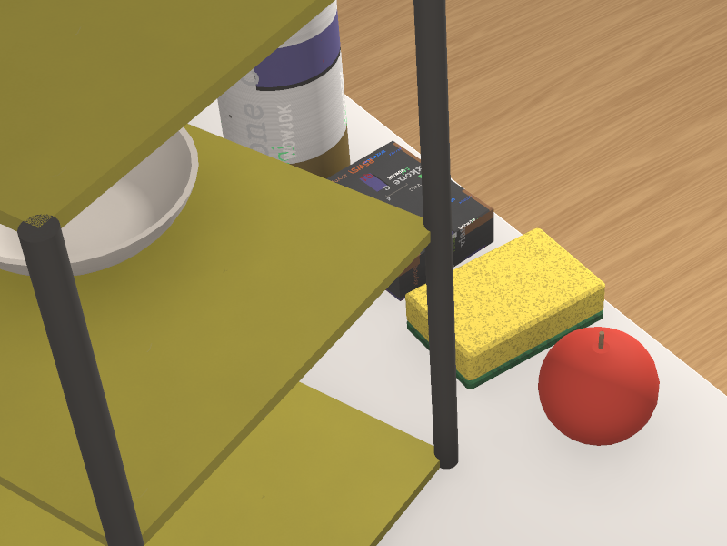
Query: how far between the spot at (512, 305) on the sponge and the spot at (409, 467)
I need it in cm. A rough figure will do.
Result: 11cm
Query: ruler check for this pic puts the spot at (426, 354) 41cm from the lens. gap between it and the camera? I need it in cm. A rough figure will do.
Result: 41cm
